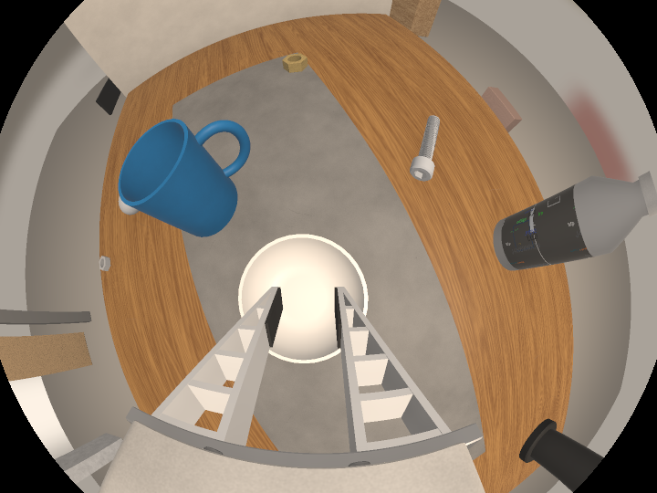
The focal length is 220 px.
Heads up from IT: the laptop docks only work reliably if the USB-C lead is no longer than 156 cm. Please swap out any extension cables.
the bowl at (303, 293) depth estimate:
18 cm.
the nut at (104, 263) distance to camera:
18 cm.
